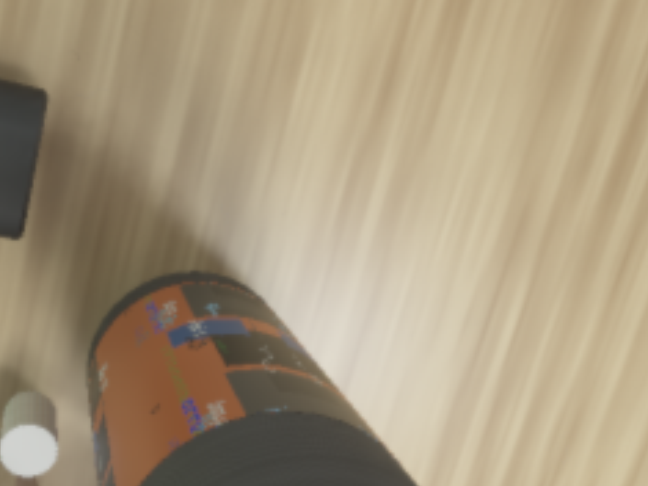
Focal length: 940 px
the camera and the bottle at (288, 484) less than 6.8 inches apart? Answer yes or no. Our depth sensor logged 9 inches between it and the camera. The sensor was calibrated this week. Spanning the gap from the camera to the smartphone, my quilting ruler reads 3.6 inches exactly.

No

